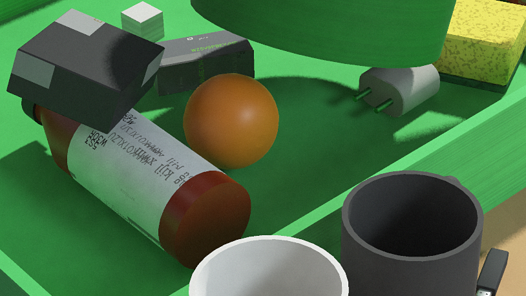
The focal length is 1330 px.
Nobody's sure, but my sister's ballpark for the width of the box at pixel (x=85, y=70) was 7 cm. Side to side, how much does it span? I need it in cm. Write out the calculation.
Distance ≈ 79.8 cm
Edge pixels: (25, 43), (144, 94)
Size in pixels = √((144 − 25)² + (94 − 43)²) = 129 px
Actual size = distance × size in pixels ÷ focal length = 79.8 × 129 ÷ 1330 = 7.7 cm
